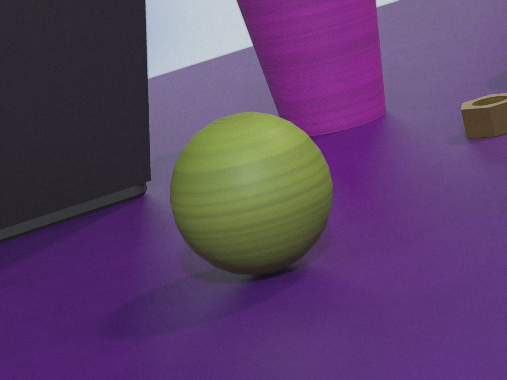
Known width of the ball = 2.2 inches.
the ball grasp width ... 2.2 inches.
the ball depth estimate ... 17.6 inches.
